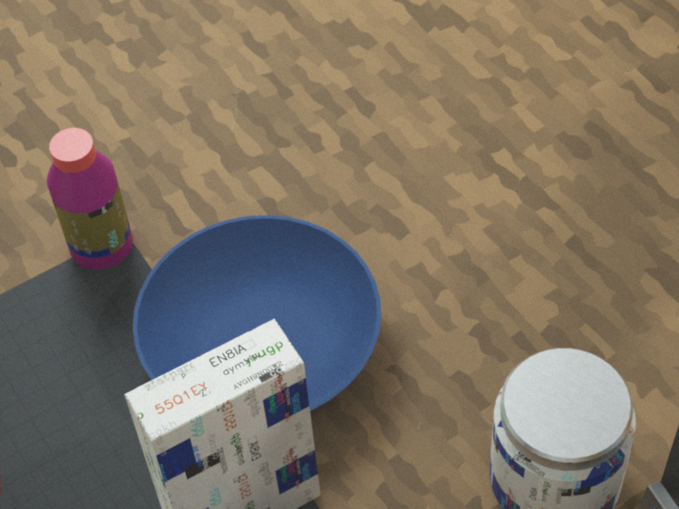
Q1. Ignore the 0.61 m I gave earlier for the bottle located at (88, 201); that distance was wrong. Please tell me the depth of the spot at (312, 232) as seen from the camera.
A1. The spot at (312, 232) is at a depth of 1.079 m.

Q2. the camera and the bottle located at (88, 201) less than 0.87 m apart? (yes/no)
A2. no

